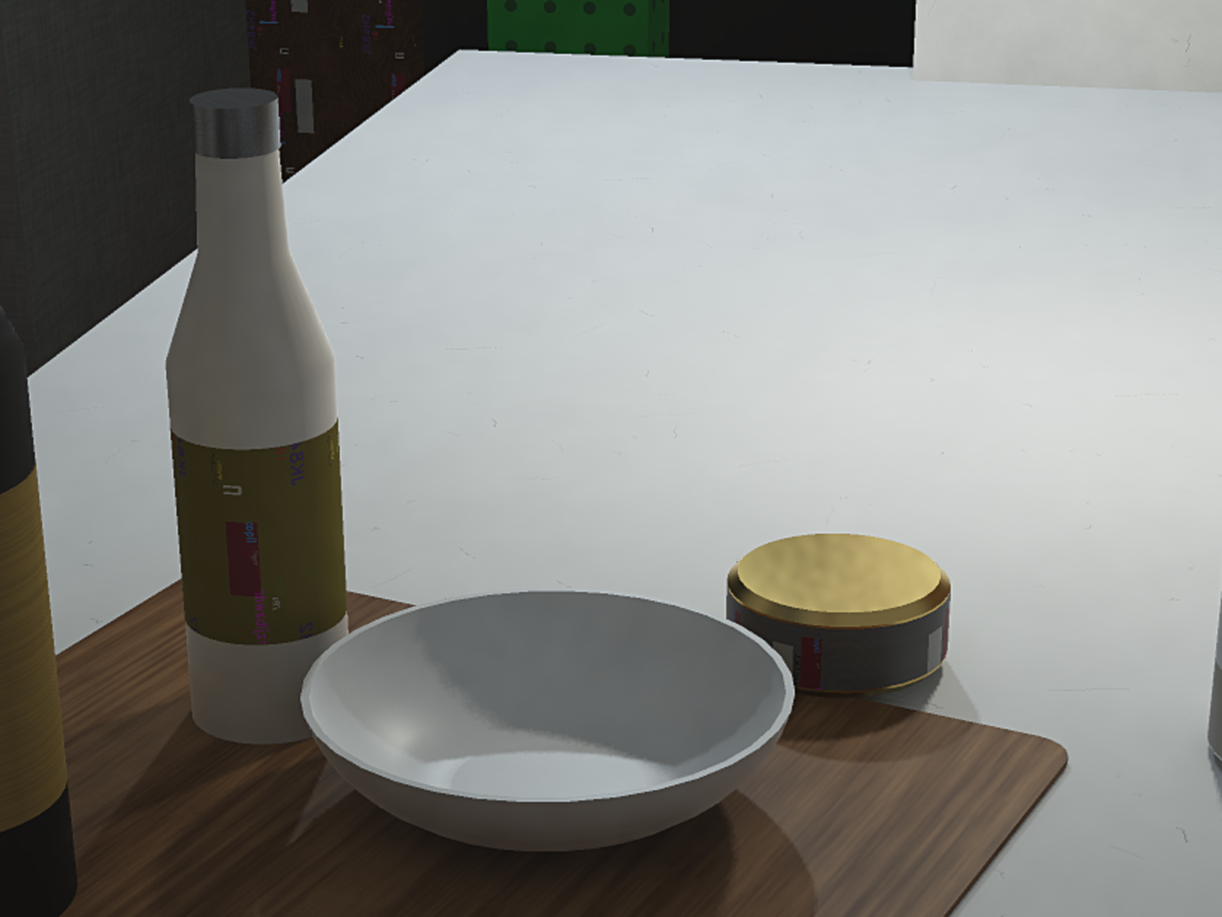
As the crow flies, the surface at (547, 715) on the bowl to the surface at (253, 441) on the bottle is 5.9 in.
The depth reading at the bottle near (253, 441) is 37 in.
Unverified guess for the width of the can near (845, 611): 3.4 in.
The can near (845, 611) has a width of 3.3 in.
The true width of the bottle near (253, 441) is 2.3 in.
